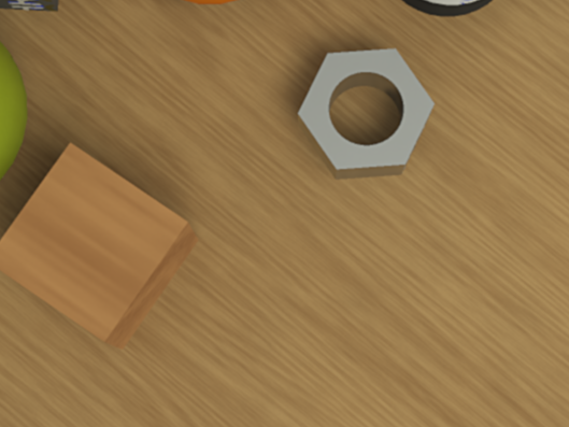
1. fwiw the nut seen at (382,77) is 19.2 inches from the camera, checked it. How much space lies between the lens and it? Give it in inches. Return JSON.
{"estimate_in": 19.2}
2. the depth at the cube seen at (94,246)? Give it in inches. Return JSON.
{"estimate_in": 17.9}
